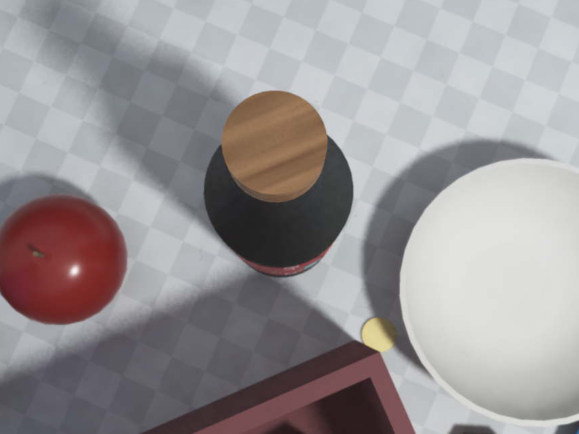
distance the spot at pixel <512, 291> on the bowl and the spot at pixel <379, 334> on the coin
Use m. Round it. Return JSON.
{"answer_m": 0.08}
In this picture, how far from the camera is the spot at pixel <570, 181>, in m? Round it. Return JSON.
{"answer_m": 0.42}
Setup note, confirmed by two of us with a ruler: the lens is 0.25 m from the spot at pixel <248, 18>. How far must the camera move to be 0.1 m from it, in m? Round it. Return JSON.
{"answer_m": 0.15}
